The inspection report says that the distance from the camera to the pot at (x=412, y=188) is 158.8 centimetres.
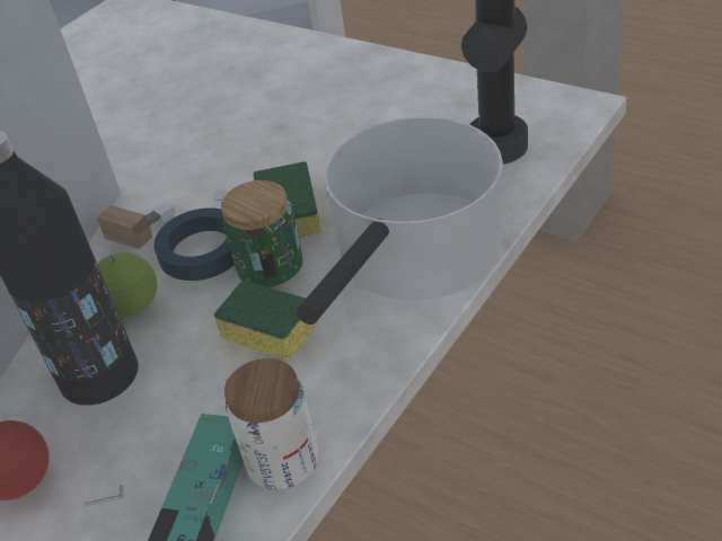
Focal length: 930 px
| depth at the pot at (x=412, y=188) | 158.8 centimetres |
